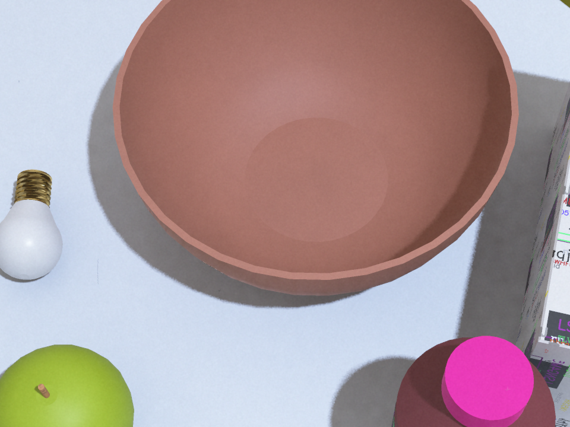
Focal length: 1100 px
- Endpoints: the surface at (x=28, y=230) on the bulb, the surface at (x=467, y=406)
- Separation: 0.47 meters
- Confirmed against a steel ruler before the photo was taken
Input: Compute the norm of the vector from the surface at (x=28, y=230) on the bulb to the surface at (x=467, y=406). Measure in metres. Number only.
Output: 0.47
